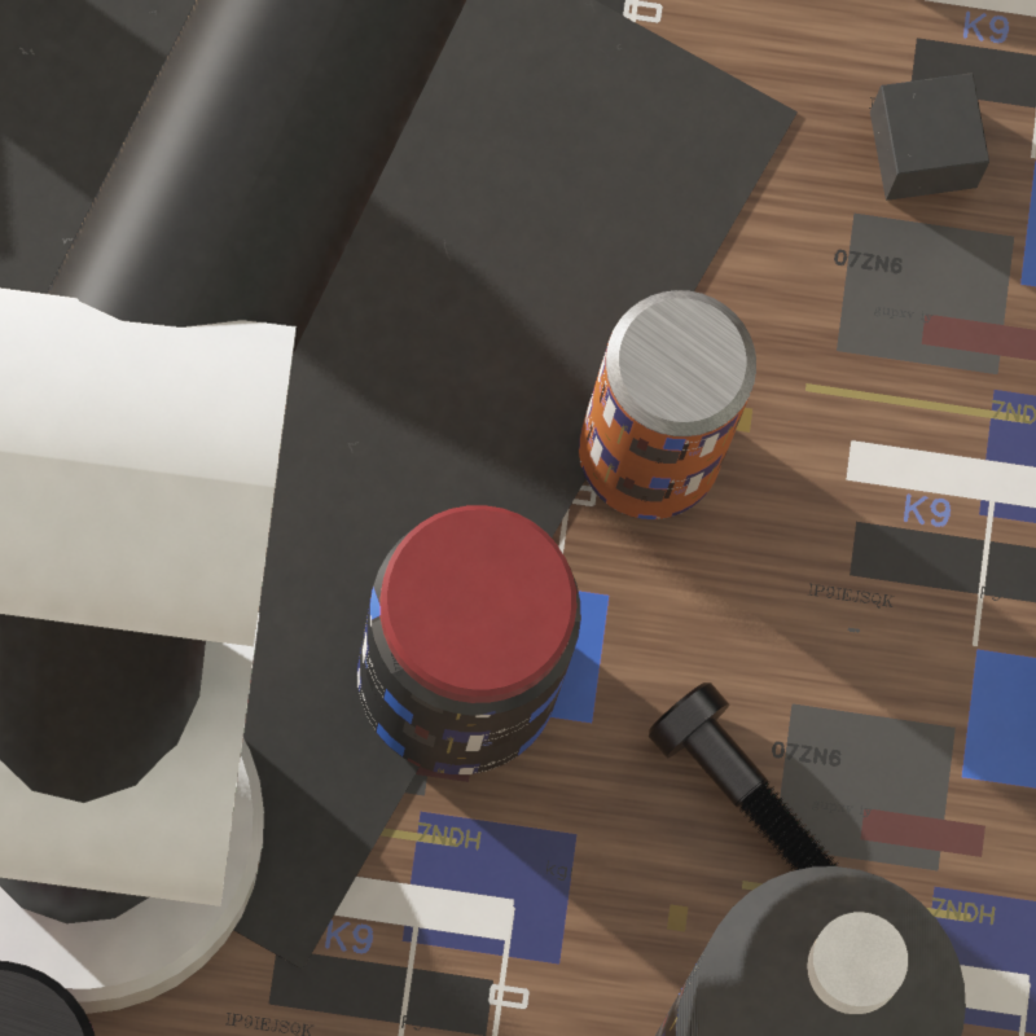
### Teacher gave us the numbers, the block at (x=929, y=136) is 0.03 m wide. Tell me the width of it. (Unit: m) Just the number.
0.03

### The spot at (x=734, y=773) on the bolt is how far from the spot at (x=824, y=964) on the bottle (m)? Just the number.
0.23

